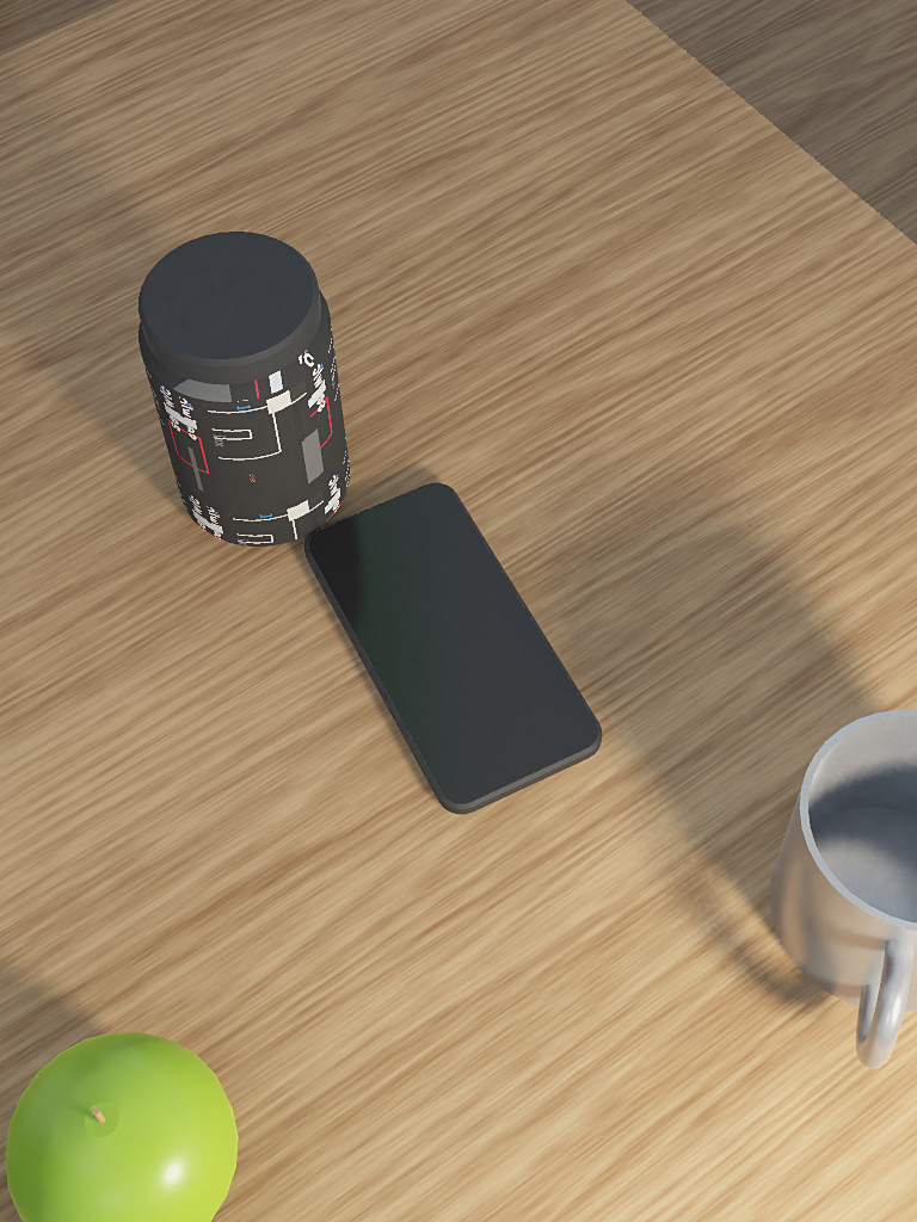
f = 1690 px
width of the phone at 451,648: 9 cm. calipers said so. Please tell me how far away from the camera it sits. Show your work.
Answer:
True size ≈ 9.0 cm (given)
Edge pixels: (376, 685), (524, 605)
Size in pixels = √((524 - 376)² + (685 - 605)²) = 168 px
Depth = focal length · true size / size in pixels = 1690 · 9.0 / 168 = 90.5 cm
